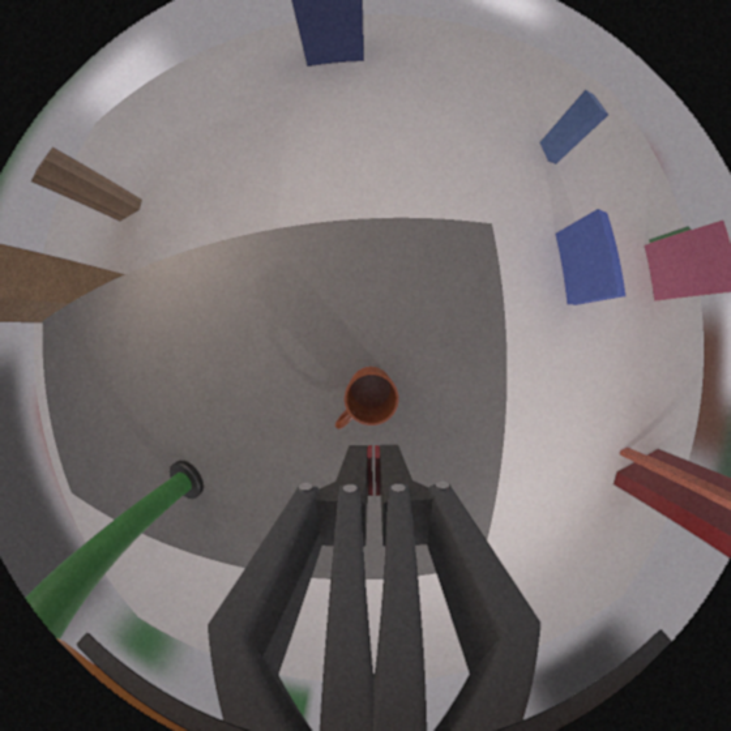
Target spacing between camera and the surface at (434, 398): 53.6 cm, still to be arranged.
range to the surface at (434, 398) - 41.4 cm
